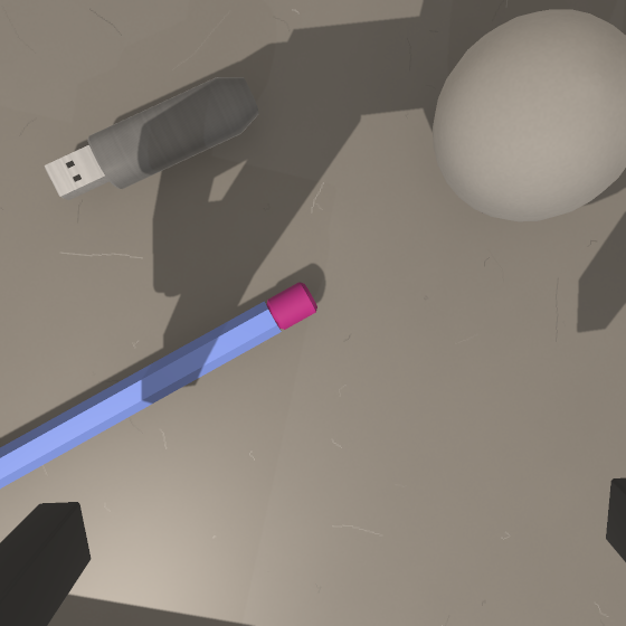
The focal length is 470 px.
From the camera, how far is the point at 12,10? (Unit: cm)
around 11.7 cm

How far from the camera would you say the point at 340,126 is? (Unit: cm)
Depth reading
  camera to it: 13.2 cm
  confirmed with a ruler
13.2 cm

